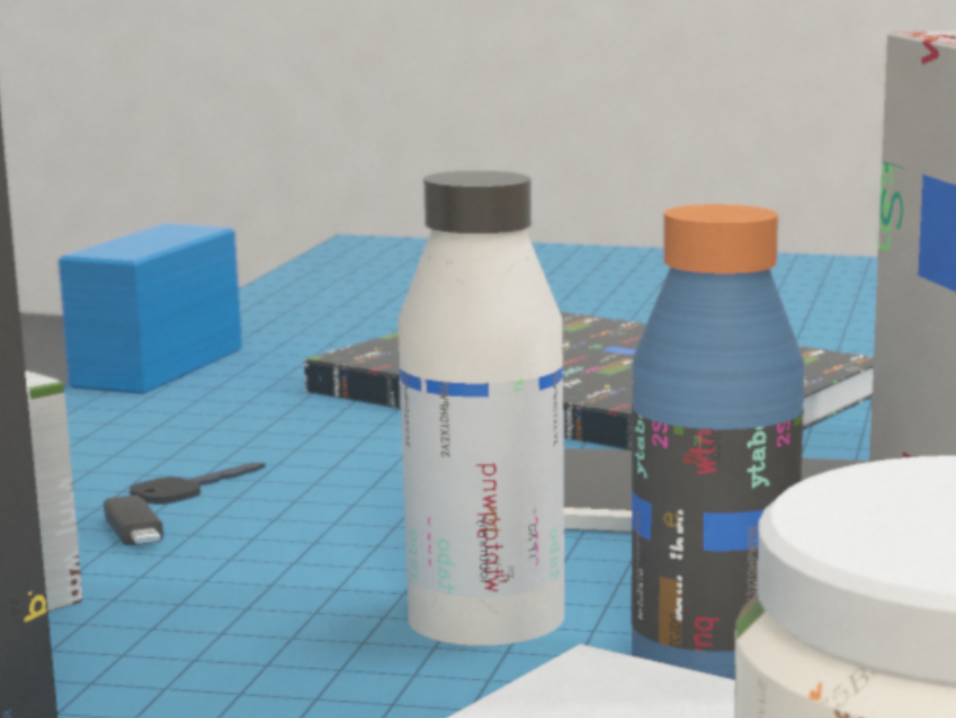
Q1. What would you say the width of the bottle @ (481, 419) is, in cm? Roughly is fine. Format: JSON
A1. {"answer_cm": 5}

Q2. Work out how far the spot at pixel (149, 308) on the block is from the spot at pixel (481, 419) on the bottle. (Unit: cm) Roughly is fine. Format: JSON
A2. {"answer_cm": 34}

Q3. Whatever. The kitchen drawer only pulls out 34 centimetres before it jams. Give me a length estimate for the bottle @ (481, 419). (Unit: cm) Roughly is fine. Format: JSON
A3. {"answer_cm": 13}

